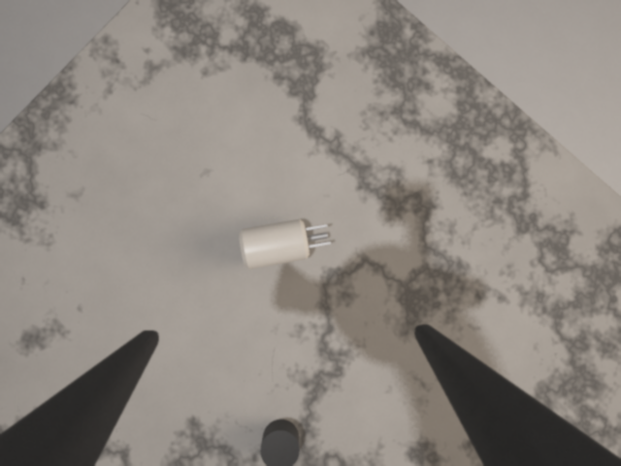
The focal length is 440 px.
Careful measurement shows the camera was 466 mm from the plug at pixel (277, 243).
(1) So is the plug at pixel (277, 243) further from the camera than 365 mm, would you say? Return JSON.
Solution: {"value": true}
